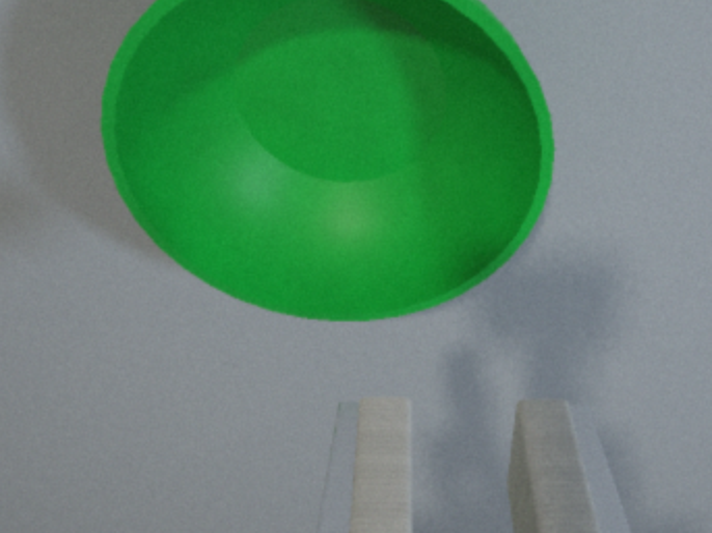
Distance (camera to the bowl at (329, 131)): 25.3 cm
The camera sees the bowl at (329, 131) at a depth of 25.3 cm.
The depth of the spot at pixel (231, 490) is 41.2 cm.
